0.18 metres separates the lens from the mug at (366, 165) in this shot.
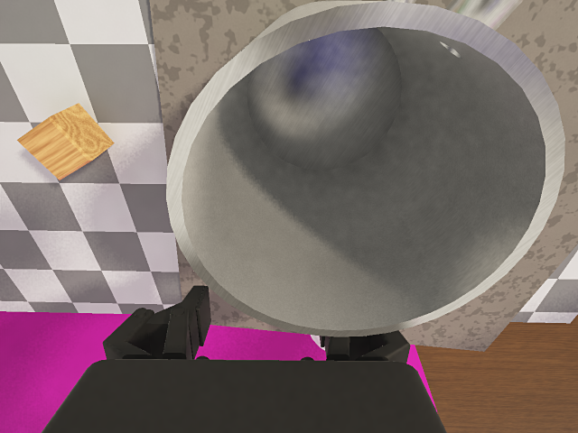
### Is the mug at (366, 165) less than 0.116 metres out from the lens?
No

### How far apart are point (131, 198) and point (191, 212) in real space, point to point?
Around 0.164 metres

